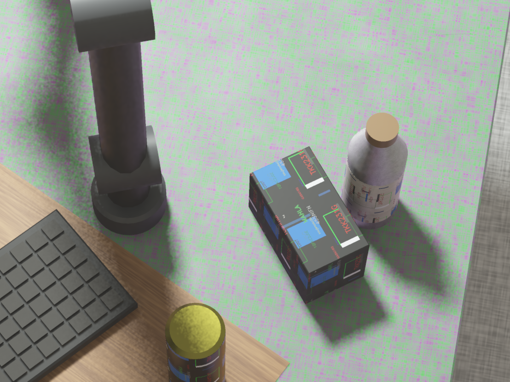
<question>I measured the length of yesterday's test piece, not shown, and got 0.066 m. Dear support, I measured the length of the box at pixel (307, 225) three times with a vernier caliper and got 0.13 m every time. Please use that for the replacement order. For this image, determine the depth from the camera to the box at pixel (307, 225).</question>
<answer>Approximately 1.5 m.</answer>
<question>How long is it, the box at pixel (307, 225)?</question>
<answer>0.13 m.</answer>
